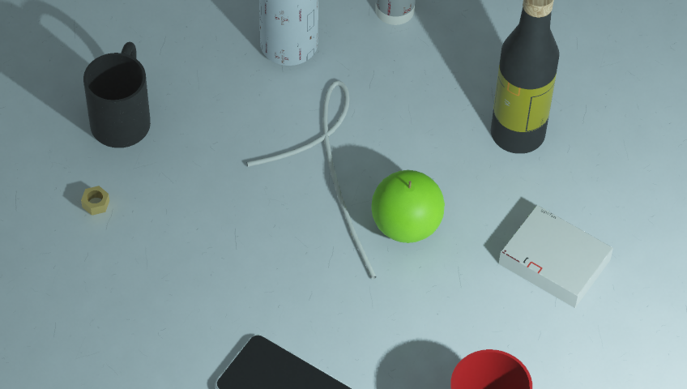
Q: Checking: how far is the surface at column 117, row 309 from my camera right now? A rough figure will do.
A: 7 ft
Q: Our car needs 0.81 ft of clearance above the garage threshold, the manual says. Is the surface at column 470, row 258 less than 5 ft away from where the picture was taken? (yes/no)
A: no
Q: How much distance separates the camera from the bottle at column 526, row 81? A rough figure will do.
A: 7 ft
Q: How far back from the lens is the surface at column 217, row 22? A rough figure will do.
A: 7 ft
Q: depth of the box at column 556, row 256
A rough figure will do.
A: 7 ft
